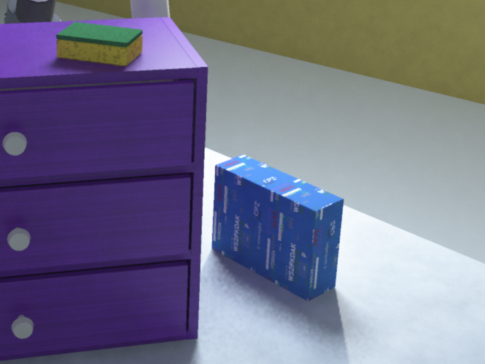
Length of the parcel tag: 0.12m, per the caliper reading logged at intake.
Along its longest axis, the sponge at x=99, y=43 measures 0.1m.
